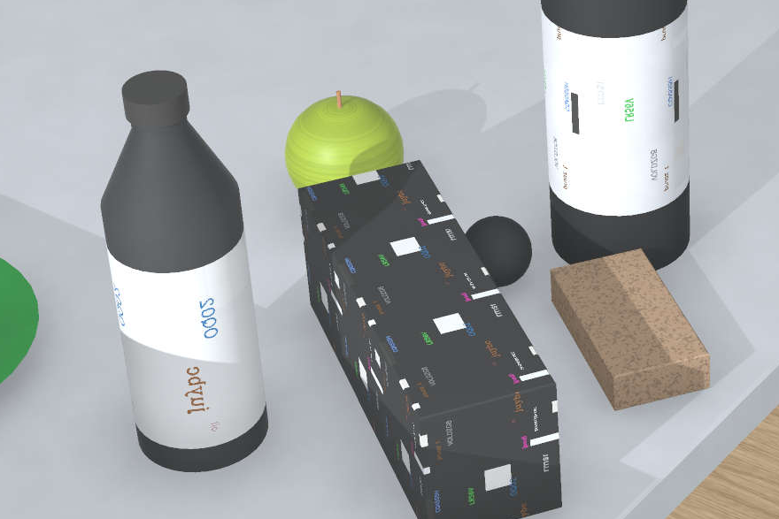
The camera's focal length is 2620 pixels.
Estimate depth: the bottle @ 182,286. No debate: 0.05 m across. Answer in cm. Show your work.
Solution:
Actual size: about 5.0 cm (from the question)
Endpoints: (113, 281), (248, 260)
Apparent size = sqrt((248 - 113)^2 + (281 - 260)^2) = 137 px
Depth = focal length * actual size / apparent size = 2620 * 5.0 / 137 = 95.6 cm
